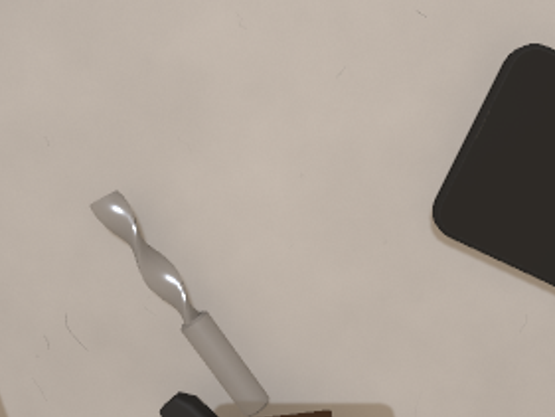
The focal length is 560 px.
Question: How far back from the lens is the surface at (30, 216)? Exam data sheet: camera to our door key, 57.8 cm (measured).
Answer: Estimated at 22.2 cm.

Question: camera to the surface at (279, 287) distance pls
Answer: Close to 21.3 cm.

